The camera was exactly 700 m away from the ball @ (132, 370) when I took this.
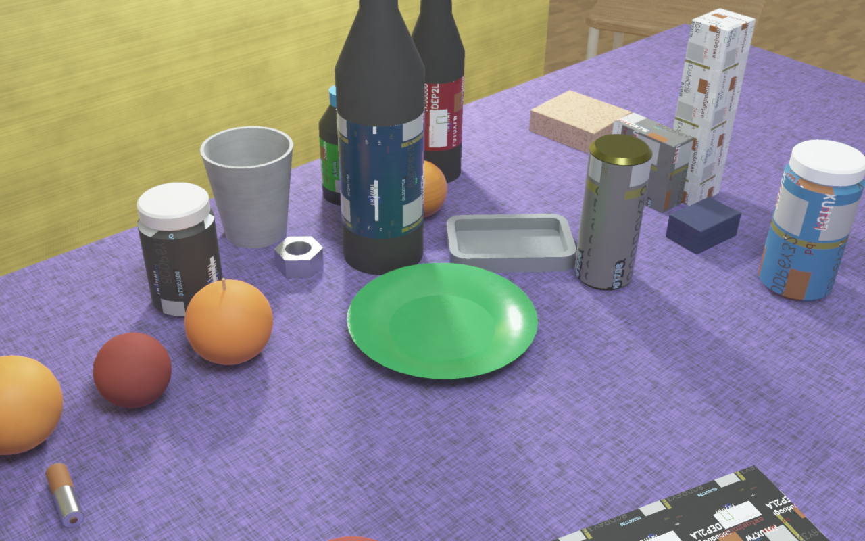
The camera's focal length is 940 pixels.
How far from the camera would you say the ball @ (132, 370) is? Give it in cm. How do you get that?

700 m can't be right, so I'll go by the picture.
True span ≈ 5.5 cm
Edges: (93, 370), (171, 370)
Span in the image = 171 − 93 = 78 px
Depth = focal length × true span / span in the image = 940 × 5.5 / 78 = 66.3 cm
